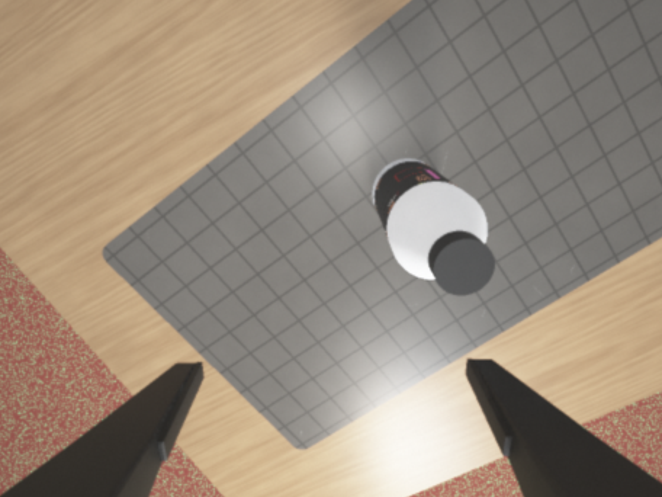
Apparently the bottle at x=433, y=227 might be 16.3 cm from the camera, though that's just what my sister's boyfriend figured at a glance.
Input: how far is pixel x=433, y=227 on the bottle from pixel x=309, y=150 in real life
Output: 15.8 cm
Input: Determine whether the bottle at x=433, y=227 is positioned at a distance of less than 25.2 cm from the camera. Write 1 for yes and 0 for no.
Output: 1
